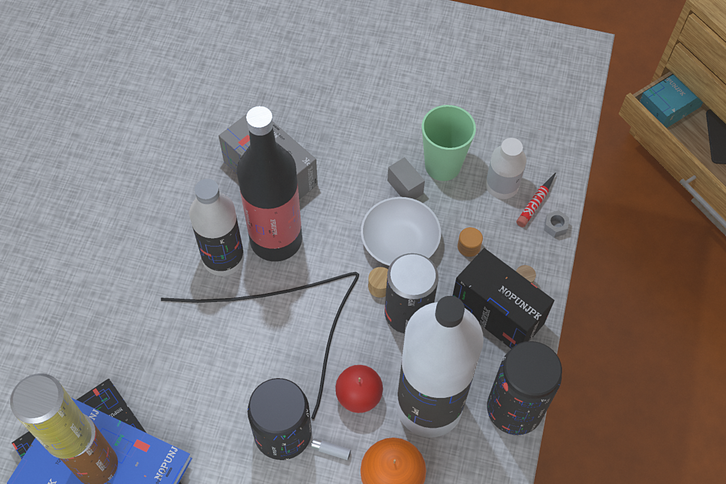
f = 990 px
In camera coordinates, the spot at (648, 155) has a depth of 2.43 metres.
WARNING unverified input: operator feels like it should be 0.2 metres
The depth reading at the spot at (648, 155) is 2.43 metres.
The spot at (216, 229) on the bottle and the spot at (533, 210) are 0.47 metres apart.
